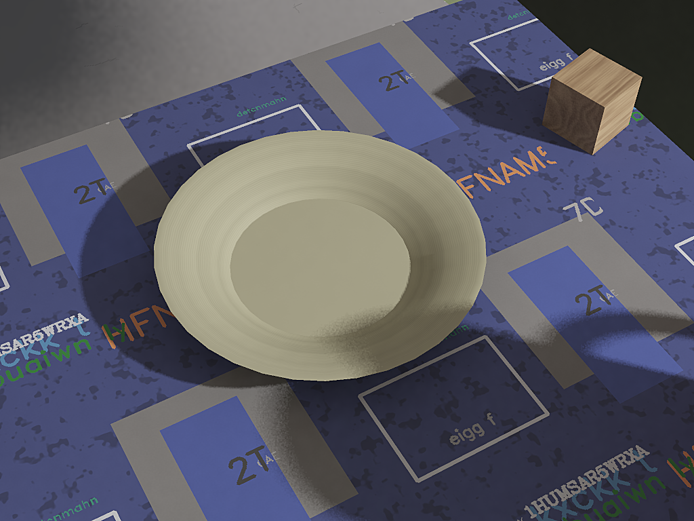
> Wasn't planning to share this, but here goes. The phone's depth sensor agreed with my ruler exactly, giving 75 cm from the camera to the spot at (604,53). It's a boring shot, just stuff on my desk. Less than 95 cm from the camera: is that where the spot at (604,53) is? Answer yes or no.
yes
